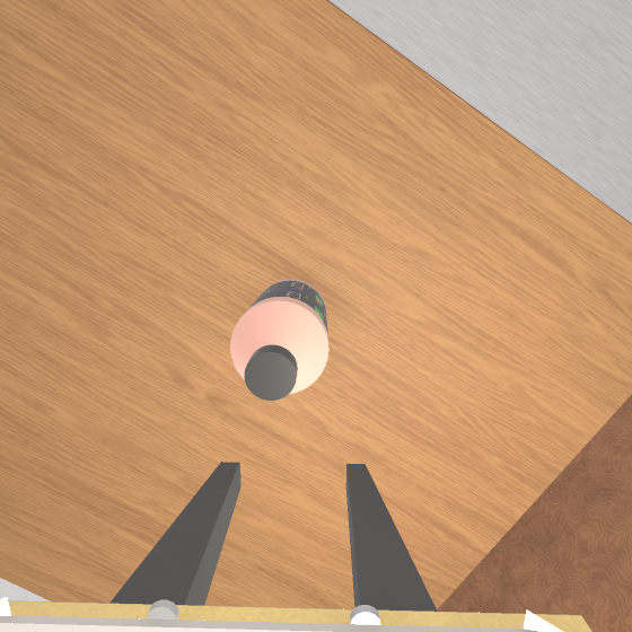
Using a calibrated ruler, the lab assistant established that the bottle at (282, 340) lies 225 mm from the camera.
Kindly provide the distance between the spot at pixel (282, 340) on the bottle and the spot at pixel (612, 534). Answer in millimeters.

531 mm

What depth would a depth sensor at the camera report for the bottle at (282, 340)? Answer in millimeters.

225 mm

